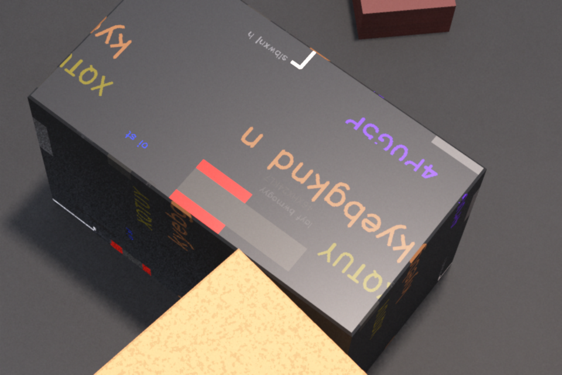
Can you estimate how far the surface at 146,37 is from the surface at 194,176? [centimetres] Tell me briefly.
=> Roughly 5.1 cm in a straight line.
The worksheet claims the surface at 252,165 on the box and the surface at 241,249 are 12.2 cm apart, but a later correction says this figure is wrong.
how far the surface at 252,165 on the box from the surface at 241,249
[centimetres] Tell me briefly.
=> ~2.8 cm
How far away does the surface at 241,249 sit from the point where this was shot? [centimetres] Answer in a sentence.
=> The depth is 44.3 cm.
